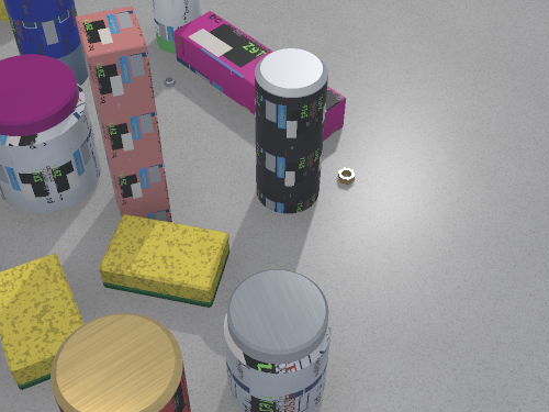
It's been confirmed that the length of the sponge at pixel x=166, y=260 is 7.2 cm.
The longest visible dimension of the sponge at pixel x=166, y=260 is 7.2 cm.
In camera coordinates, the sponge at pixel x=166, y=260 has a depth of 47.1 cm.
